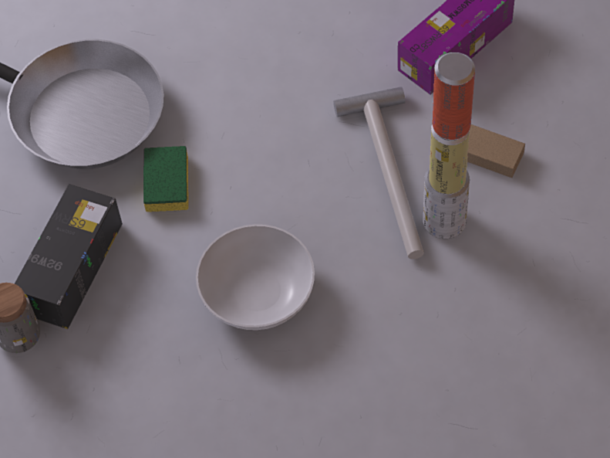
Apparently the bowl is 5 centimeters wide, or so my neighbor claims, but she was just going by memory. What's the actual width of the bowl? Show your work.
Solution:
Distance ≈ 235.4 cm
Edges: (196, 276), (314, 276)
Apparent span = 314 - 196 = 118 px
Focal length ≈ 1610 px
True span = distance * apparent span / focal length = 235.4 * 118 / 1610 = 17.3 cm
